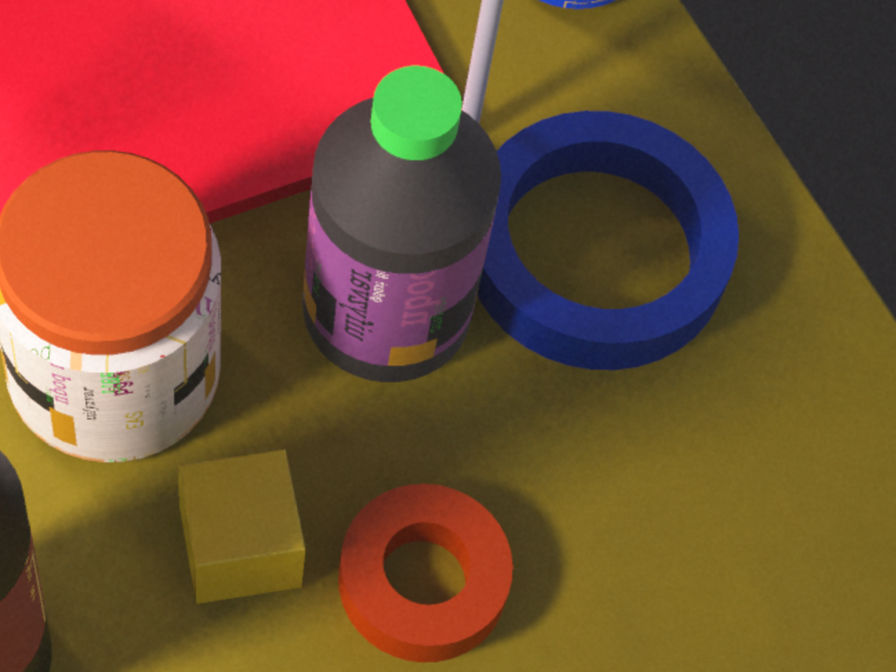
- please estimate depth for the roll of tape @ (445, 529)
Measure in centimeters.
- 83.1 centimetres.
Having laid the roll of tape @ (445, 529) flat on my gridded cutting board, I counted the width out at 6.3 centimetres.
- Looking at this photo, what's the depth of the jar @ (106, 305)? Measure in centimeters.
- 78 centimetres from the camera.
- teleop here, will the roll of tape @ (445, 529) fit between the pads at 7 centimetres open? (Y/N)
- Y
